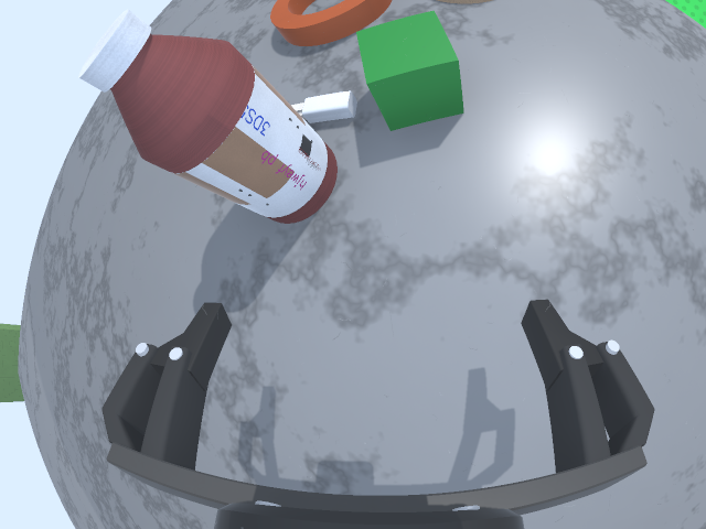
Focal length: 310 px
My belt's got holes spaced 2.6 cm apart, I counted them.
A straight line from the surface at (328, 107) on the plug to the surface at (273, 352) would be 16.2 cm long.
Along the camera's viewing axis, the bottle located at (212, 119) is 9.9 cm out.
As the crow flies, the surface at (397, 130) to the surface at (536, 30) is 14.1 cm.
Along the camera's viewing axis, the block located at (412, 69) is 13 cm out.
